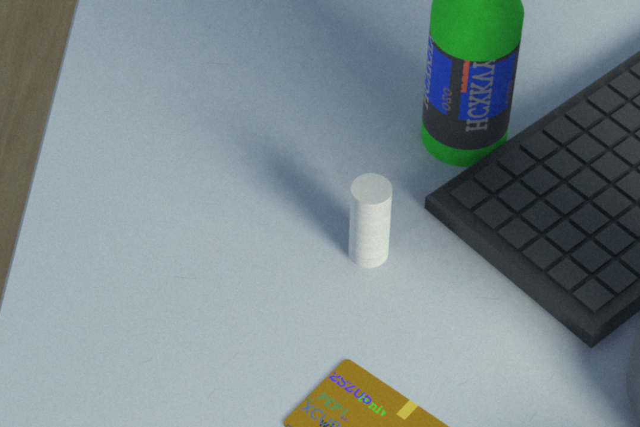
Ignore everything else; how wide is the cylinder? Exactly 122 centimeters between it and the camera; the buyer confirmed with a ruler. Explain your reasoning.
Depth ≈ 122.0 cm, as given
Opposite edges: (349, 219), (389, 221)
Span in the image = sqrt((389 - 349)^2 + (221 - 219)^2) = 40 px
Focal length ≈ 1640 px
True span = depth * span in the image / focal length = 122.0 * 40 / 1640 = 3.0 cm
